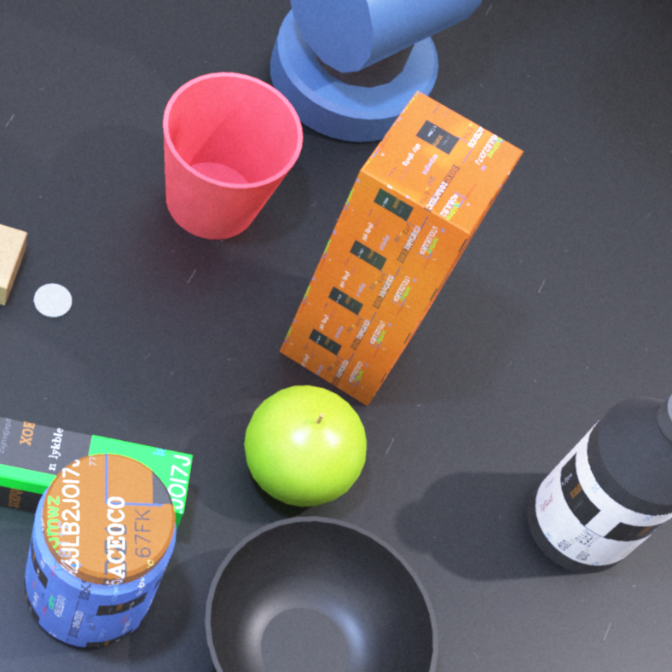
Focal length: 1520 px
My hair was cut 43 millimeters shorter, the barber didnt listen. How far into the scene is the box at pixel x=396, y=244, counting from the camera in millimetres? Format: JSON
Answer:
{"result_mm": 843}
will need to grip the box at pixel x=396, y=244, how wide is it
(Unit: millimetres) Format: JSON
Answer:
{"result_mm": 68}
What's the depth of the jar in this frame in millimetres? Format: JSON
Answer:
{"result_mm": 792}
